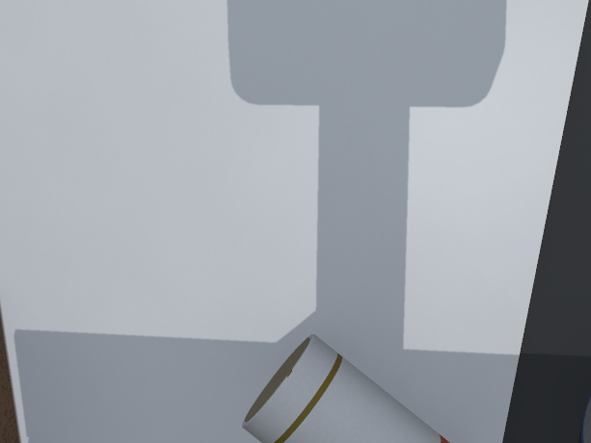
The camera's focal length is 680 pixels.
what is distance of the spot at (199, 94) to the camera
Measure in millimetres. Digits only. 158
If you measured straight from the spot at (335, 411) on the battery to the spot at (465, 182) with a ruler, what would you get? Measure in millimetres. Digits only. 58
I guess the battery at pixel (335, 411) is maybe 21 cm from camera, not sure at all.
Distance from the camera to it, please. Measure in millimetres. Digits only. 141
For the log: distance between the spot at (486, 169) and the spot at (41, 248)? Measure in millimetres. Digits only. 110
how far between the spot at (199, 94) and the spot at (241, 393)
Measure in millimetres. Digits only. 74
